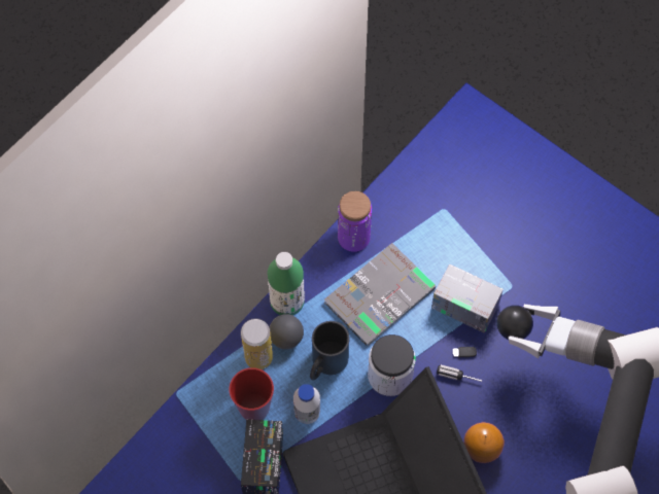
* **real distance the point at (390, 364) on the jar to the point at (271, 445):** 0.9 feet
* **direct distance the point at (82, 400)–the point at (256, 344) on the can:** 2.3 feet
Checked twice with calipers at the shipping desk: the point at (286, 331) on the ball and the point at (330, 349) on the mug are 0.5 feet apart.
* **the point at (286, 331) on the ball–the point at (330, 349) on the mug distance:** 0.5 feet
